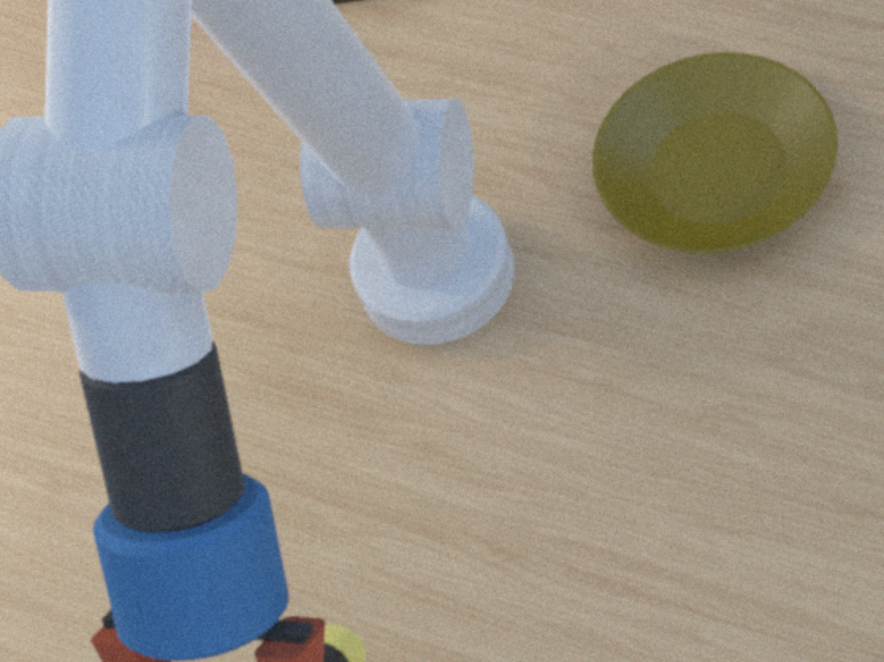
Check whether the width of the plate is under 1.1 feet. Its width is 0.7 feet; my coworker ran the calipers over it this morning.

yep

